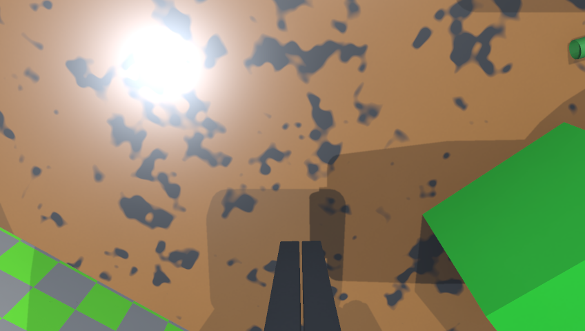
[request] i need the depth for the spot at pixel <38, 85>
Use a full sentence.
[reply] The distance between the lens and the spot at pixel <38, 85> is 5 inches.
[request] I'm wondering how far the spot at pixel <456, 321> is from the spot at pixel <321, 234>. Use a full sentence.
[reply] In the real scene, the spot at pixel <321, 234> and the spot at pixel <456, 321> are separated by 2 inches, point to point.
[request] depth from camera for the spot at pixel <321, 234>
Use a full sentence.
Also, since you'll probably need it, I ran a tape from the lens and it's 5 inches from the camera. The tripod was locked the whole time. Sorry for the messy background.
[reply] The spot at pixel <321, 234> has a depth from the camera of 5 inches.
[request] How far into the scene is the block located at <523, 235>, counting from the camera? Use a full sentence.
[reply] The scene depth at the block located at <523, 235> is 4 inches.
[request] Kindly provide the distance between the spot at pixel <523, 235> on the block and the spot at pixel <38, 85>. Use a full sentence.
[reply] Measured in 3D, the distance from the spot at pixel <523, 235> on the block to the spot at pixel <38, 85> is 5 inches.
